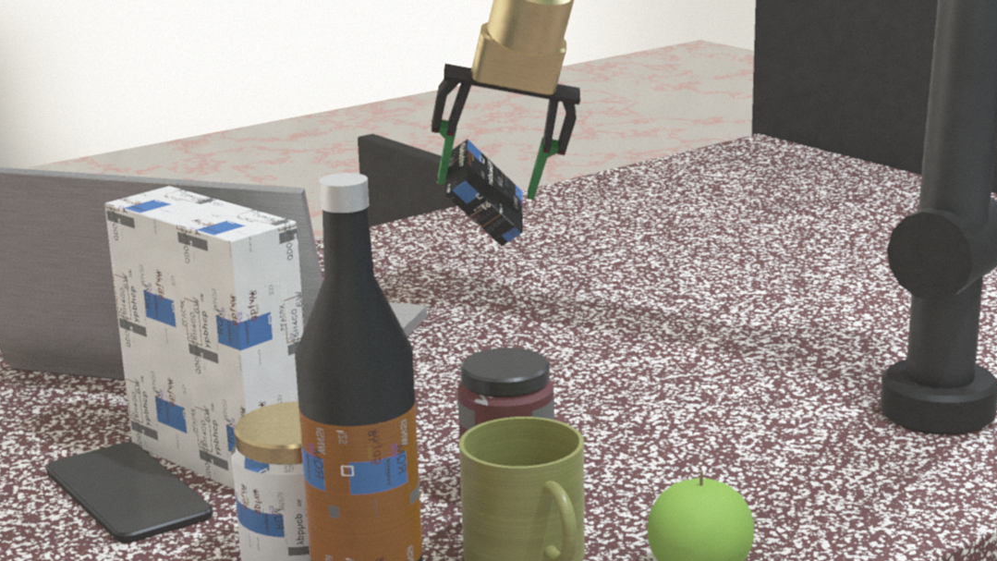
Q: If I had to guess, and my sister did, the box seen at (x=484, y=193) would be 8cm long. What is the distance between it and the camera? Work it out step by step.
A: True span ≈ 9.7 cm
Edges: (450, 161), (522, 230)
Span in pixels = √((522 - 450)² + (230 - 161)²) = 100 px
Focal length ≈ 1730 px
Distance from the camera = focal length · true span / span in pixels = 1730 · 9.7 / 100 = 167.8 cm
